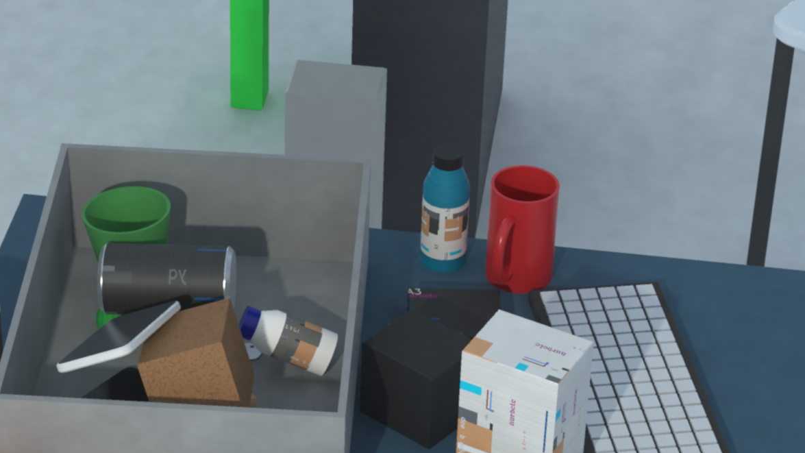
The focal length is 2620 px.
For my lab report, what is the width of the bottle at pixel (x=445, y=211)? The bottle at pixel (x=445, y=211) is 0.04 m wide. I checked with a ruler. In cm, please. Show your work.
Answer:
True size: about 4.0 cm (given)
There's nothing to calculate: the width is 4.0 cm.
